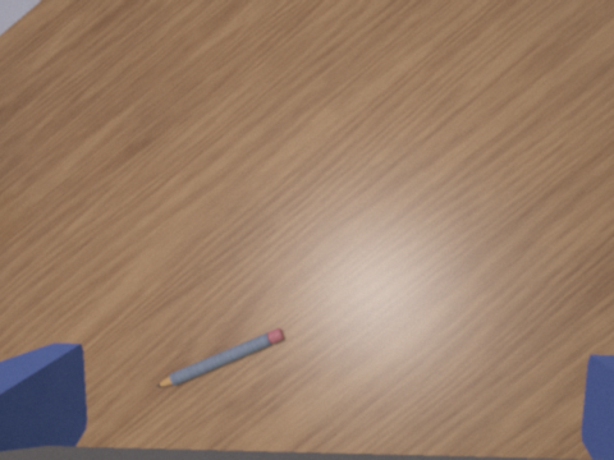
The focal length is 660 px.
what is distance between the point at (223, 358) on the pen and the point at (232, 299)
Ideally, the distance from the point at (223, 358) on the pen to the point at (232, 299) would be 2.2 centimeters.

Roughly 3.8 centimeters.

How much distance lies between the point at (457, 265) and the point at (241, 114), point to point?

Around 17.5 centimeters.

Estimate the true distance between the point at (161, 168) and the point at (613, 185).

Straight line: 28.7 centimeters.

